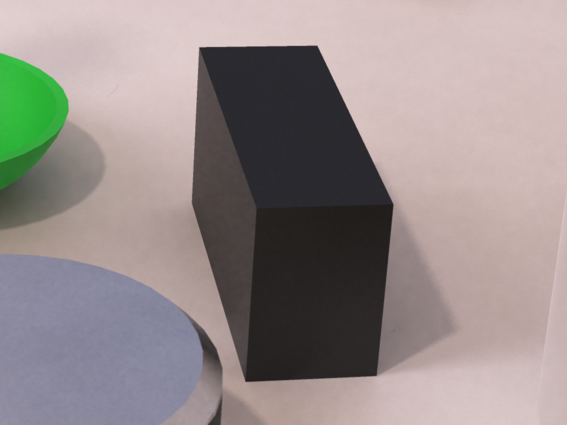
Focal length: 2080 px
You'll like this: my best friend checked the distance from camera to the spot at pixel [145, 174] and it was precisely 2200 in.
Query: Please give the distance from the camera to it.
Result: About 21.5 in, going by the photo. Is 2200 in a typo?
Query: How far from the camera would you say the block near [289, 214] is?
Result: roughly 17.3 in
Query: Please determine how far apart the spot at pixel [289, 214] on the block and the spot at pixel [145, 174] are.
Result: roughly 4.4 in
